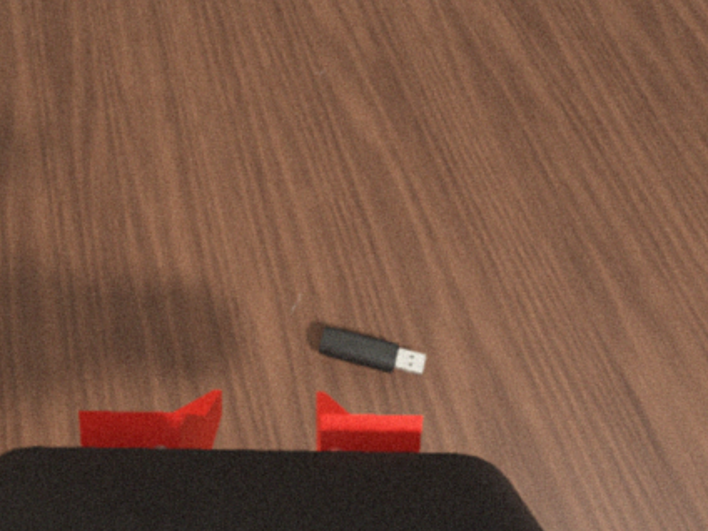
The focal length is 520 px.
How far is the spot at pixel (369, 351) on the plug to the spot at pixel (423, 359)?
23 mm
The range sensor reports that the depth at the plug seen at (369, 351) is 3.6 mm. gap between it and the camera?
About 222 mm, going by the photo. Is 3.6 mm a typo?
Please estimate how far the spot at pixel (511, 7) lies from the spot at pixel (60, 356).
315 mm
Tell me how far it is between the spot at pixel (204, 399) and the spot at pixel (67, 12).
287 mm
